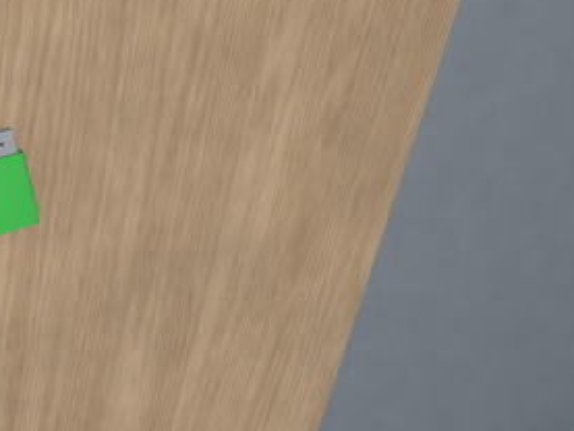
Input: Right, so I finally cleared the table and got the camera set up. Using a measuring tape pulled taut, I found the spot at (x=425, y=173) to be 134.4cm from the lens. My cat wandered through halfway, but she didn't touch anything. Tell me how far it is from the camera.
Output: 134.4cm
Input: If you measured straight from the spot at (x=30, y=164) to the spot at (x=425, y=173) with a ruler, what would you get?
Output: 106.5cm
